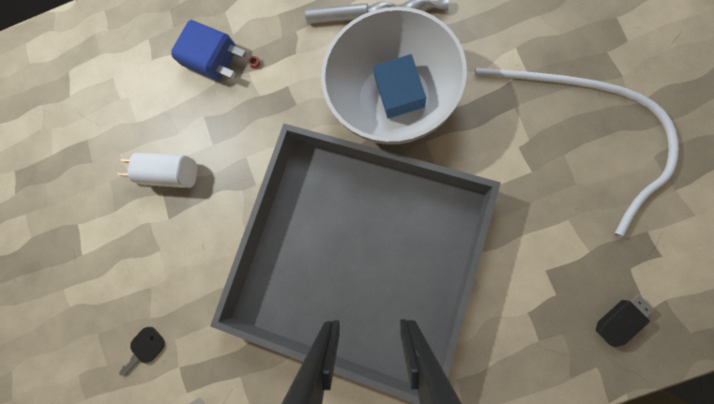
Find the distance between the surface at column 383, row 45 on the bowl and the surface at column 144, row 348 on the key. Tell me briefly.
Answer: Estimated: 32.9 cm.
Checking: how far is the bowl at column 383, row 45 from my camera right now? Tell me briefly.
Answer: It's 30.6 cm away.
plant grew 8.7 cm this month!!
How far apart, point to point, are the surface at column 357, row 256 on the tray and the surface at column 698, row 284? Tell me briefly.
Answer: Around 26 cm.
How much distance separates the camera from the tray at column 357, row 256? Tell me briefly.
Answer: 29.1 cm from the camera.
